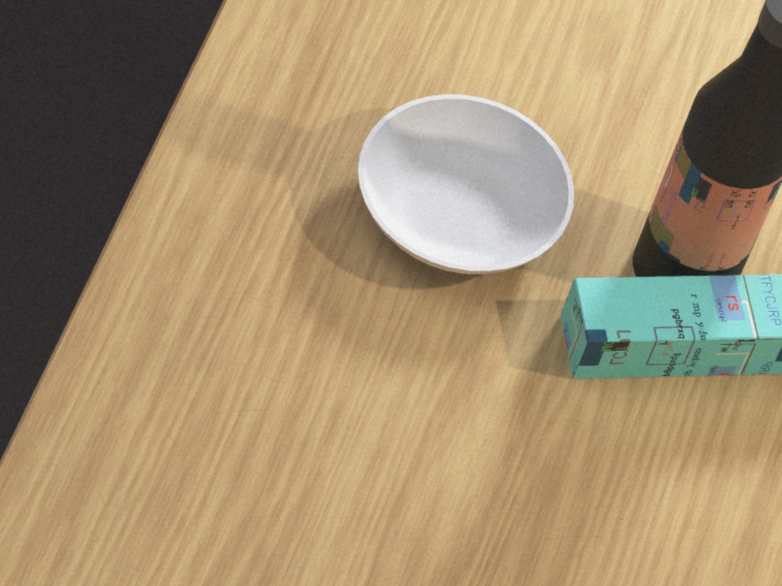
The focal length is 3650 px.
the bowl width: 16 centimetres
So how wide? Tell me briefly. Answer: For the bowl, the width is 16 centimetres.
